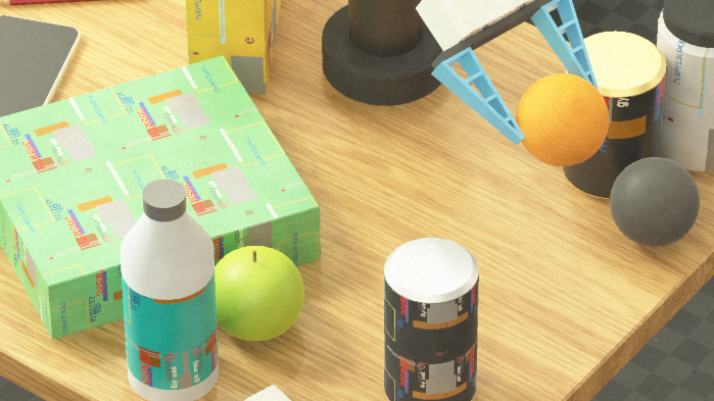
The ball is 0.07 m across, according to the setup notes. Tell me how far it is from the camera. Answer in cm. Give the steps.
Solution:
Actual size = 7.0 cm, as given
Opposite edges: (610, 202), (699, 202)
Size in the image = 699 − 610 = 89 px
Focal length ≈ 4030 px
Depth = focal length × actual size / size in the image = 4030 × 7.0 / 89 = 317.0 cm
